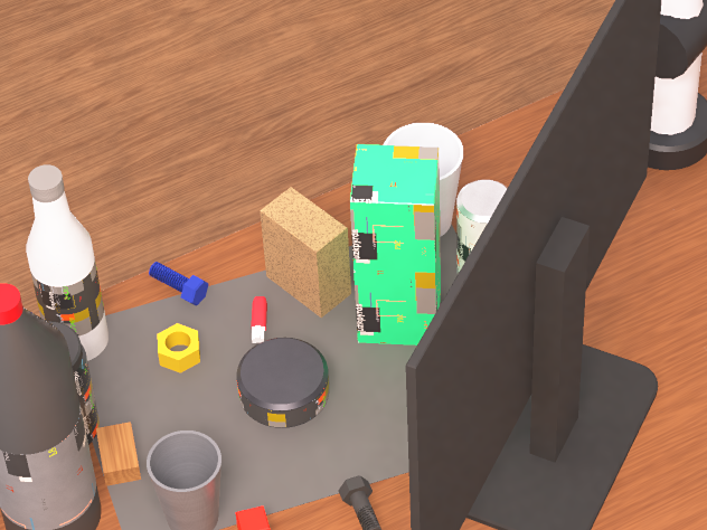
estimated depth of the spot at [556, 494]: 7 feet
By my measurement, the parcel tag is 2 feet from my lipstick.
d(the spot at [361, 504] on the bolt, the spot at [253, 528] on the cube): 0.3 feet
